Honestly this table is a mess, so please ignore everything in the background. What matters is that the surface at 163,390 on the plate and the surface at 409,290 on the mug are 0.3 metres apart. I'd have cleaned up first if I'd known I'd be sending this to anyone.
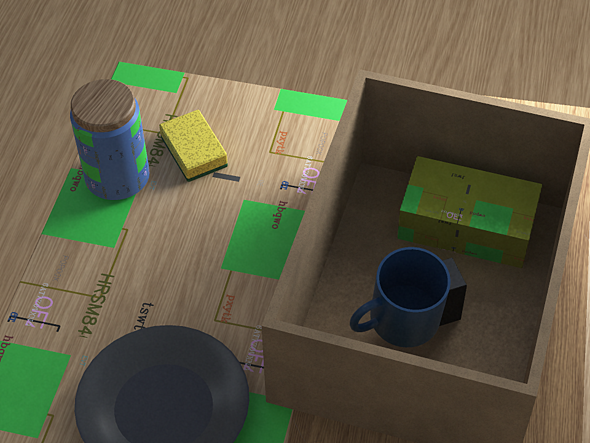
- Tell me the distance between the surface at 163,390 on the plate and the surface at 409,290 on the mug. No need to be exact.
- 0.3 metres.
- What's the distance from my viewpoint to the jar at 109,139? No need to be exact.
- About 1.5 metres.
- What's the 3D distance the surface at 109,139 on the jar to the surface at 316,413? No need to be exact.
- About 0.4 metres.
